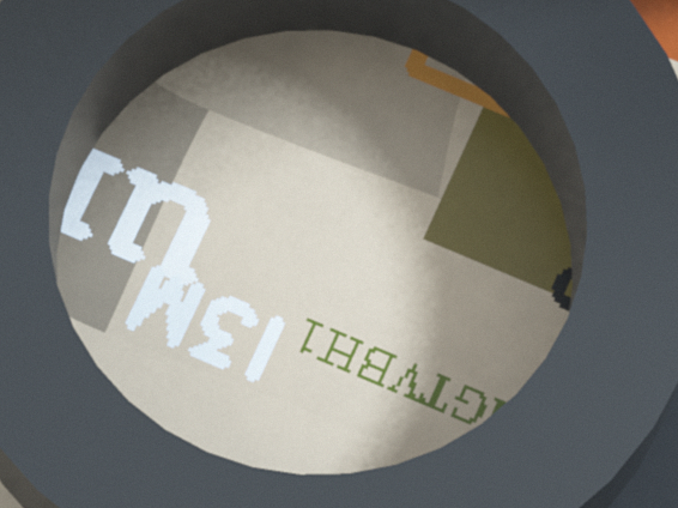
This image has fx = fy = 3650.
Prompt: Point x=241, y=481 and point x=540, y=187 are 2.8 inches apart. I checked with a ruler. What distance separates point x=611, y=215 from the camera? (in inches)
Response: 19.9

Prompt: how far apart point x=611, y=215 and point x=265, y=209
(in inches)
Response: 2.1

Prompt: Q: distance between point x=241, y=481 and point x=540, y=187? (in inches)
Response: 2.8

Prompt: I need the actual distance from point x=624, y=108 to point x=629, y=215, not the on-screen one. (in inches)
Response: 0.6

